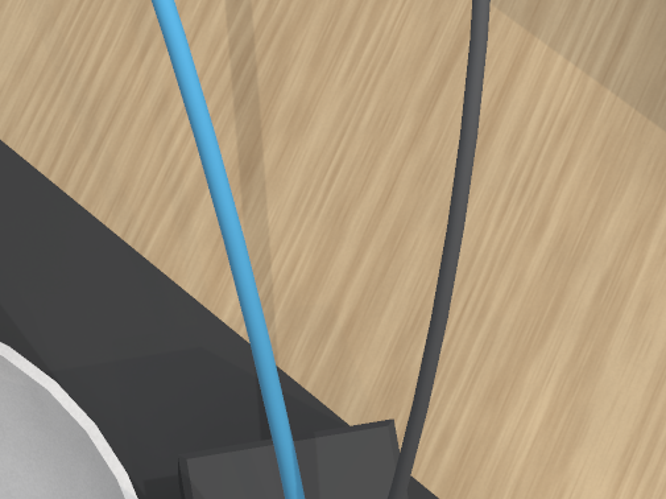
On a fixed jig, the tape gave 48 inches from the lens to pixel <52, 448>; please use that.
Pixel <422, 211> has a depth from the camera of 50.6 inches.
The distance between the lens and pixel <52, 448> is 48 inches.
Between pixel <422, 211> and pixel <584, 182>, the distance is 2 inches.
